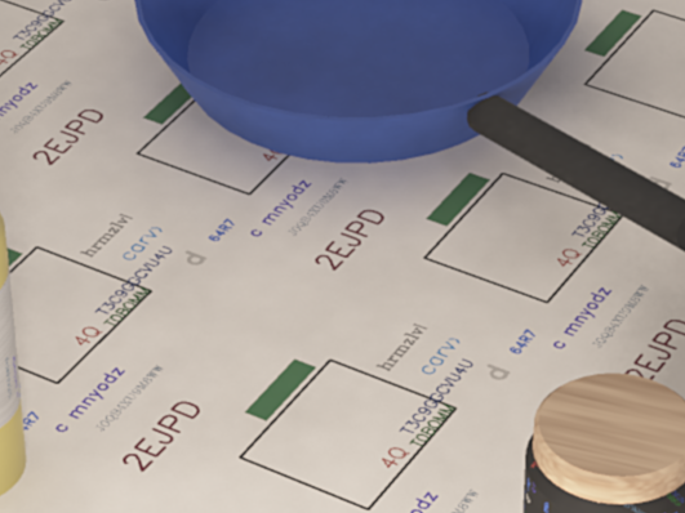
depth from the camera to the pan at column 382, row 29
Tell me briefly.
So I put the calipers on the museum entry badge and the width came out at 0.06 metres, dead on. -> Somewhere near 1.75 metres.
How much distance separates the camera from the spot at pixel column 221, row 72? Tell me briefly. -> Approximately 1.72 metres.
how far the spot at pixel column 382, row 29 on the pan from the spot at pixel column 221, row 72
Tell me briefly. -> Somewhere around 0.1 metres.
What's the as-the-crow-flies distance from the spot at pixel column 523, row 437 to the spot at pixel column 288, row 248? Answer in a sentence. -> I get 0.18 metres.
